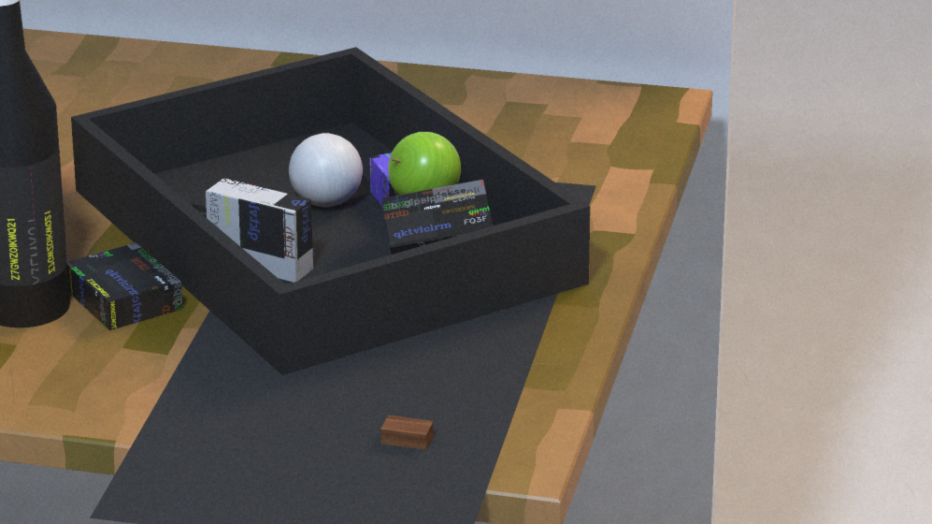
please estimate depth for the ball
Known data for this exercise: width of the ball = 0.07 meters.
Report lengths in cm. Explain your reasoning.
Physical span ≈ 7.0 cm (as stated)
Edge pixels: (289, 170), (362, 170)
Span in pixels = 362 − 289 = 73 px
Focal length ≈ 2910 px
Depth = focal length × physical span / span in pixels = 2910 × 7.0 / 73 = 279.0 cm
